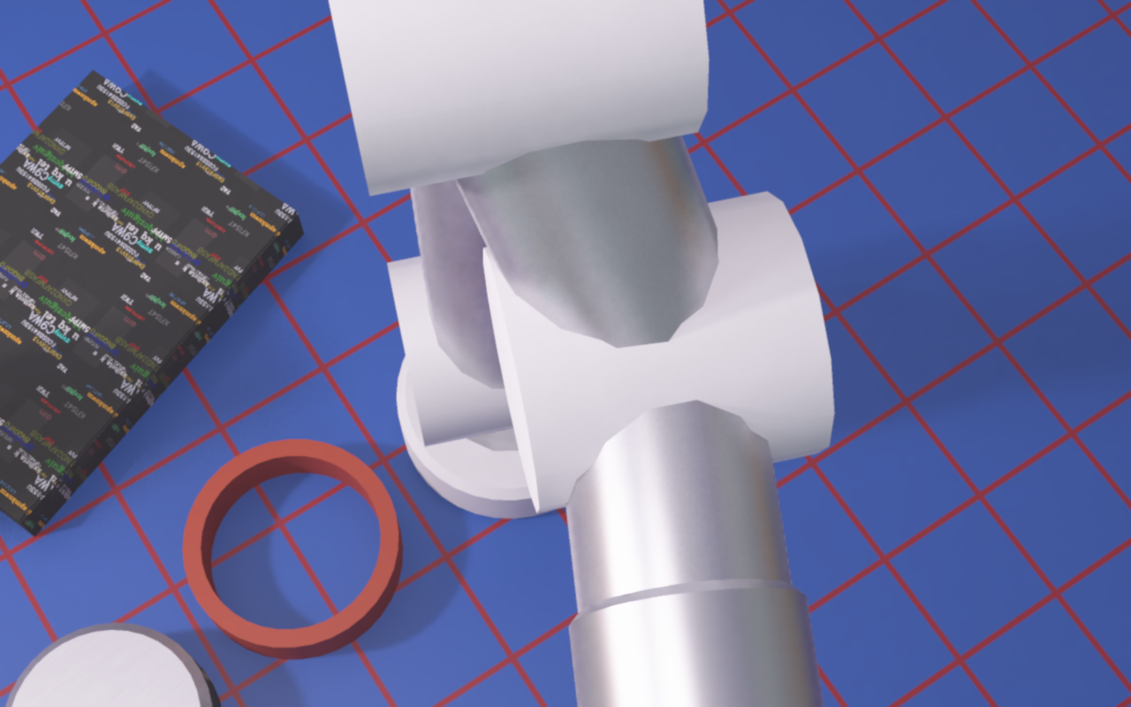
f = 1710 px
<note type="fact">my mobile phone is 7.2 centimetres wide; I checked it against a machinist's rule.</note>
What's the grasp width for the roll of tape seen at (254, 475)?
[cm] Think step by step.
Depth ≈ 72.4 cm
Endpoints: (189, 584), (396, 515)
Span in the image = sqrt((396 - 189)^2 + (584 - 515)^2) = 218 px
True span = depth * span in the image / focal length = 72.4 * 218 / 1710 = 9.2 cm
